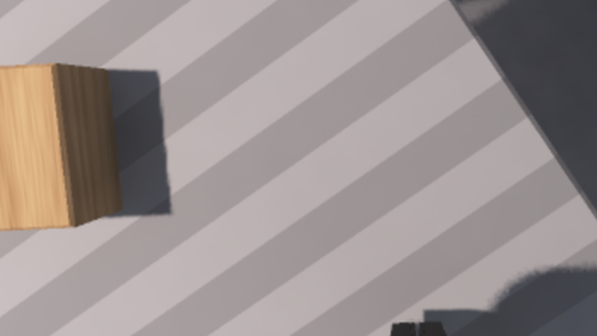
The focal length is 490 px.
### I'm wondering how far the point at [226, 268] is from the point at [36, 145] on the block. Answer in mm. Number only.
67

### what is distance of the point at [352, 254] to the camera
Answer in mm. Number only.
168

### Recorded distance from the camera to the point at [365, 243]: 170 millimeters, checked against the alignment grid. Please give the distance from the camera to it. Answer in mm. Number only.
170

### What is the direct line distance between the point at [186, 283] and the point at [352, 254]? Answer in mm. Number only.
60

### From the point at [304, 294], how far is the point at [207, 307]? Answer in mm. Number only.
35

